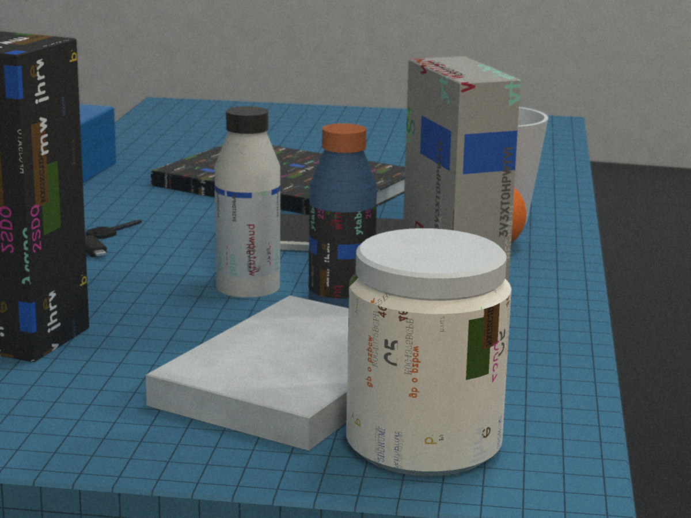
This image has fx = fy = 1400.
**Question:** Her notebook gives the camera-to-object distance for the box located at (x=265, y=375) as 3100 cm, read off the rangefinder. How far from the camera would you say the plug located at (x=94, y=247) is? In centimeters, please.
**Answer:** 108.4 cm

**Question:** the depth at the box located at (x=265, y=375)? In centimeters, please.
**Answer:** It looks closer to 82.2 cm, so I'd double-check that 3100 cm.

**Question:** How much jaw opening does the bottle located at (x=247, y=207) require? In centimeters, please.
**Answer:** 4.6 cm

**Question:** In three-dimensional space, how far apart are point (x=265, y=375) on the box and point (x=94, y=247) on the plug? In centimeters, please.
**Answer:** 31 cm

